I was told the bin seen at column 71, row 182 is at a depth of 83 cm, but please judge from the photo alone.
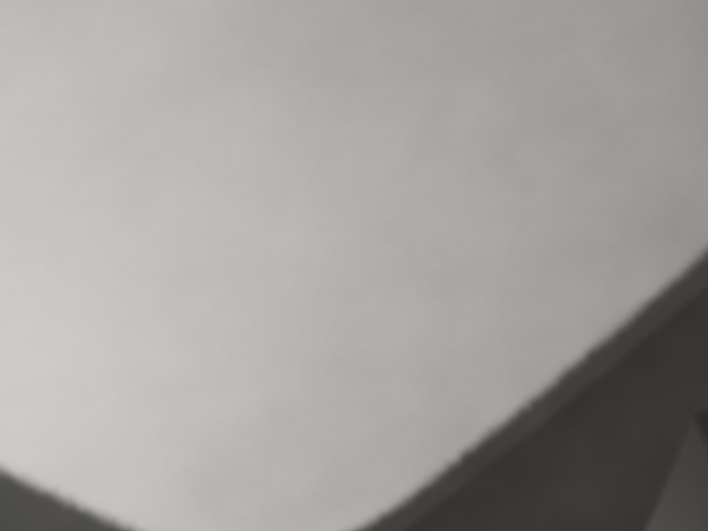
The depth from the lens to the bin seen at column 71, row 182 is 18.4 cm.
